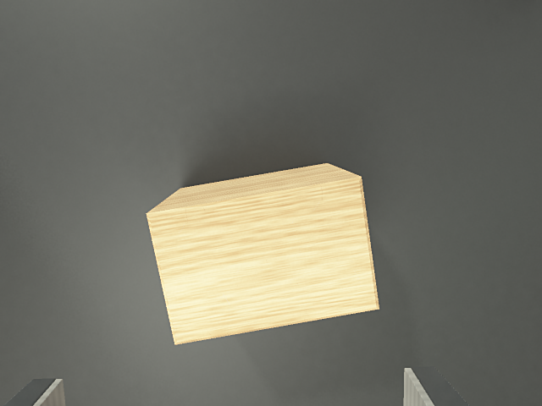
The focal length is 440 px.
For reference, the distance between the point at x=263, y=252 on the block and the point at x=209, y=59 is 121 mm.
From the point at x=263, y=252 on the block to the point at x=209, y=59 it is 121 mm.
